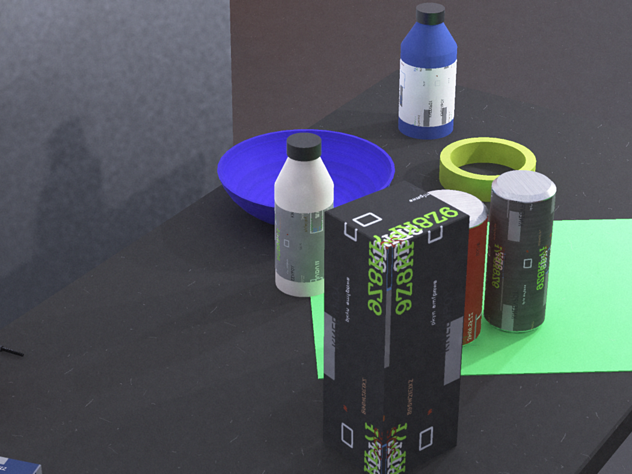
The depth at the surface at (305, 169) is 1381 millimetres.
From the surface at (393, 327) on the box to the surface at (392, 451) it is 110 millimetres.
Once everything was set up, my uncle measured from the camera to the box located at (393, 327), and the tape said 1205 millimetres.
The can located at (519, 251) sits 1416 millimetres from the camera.
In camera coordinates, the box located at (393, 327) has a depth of 1205 millimetres.
